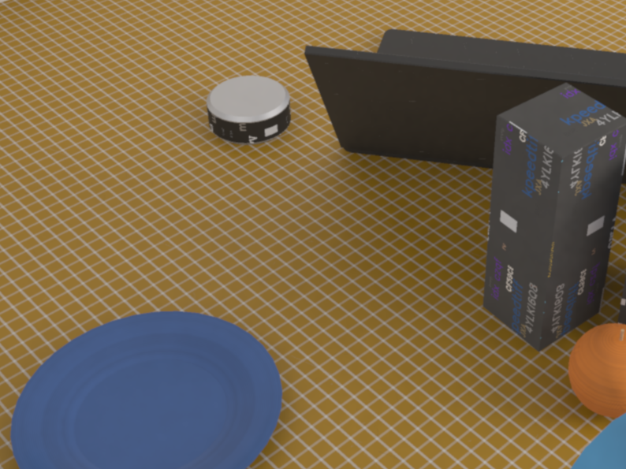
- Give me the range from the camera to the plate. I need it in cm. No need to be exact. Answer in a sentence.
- Relative to the camera, the plate sits at a depth of 84 cm.
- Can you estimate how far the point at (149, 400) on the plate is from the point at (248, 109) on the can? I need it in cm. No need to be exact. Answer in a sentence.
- Measured point to point, the point at (248, 109) on the can and the point at (149, 400) on the plate are 36 cm apart.
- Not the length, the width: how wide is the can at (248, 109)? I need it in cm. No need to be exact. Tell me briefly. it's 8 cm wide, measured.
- In reality, the can at (248, 109) is 8 cm wide.
